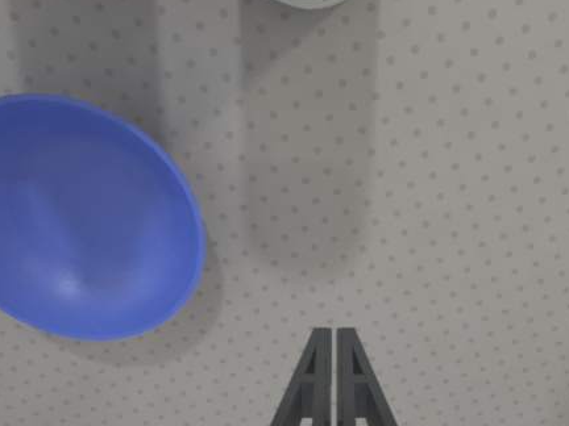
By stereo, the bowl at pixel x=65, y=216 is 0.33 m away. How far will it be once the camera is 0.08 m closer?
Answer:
0.25 m
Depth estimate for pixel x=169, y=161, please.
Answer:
0.265 m
